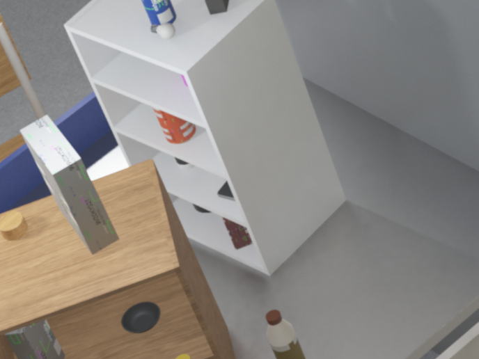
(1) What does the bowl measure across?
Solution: Approximately 0.07m
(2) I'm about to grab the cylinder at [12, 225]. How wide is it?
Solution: Approximately 0.05m
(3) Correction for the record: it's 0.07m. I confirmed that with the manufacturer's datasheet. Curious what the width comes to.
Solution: 0.07m
